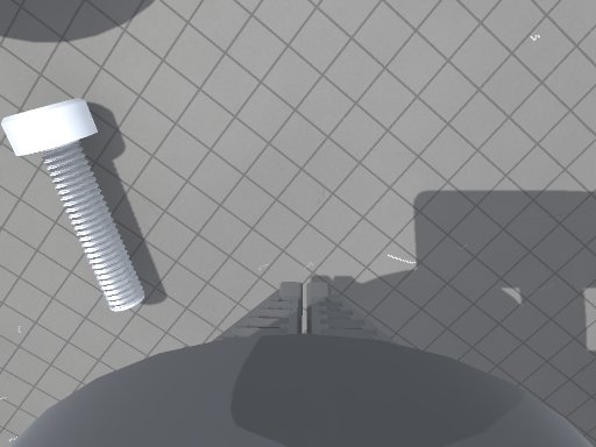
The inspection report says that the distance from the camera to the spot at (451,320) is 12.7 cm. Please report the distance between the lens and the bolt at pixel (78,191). 10.3 cm
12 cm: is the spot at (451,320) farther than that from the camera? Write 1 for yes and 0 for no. 1
